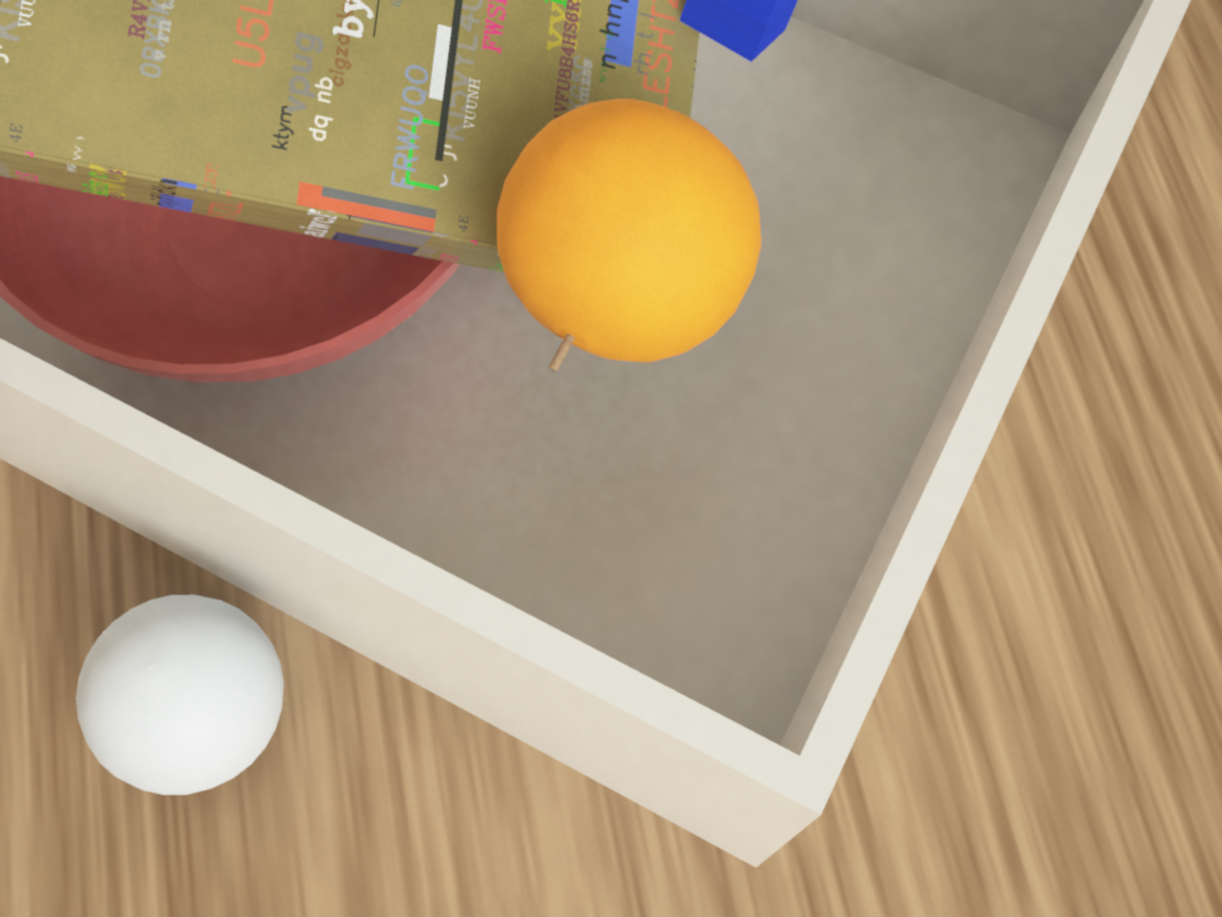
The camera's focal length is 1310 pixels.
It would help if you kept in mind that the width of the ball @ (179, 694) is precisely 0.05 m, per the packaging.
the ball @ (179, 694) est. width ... 0.05 m
